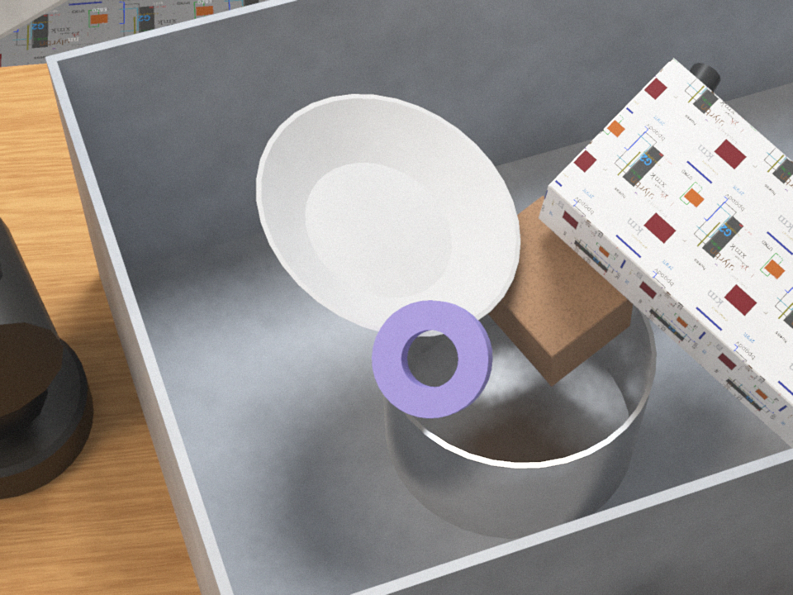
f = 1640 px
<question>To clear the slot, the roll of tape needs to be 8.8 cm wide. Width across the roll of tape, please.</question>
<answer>around 6.7 cm</answer>
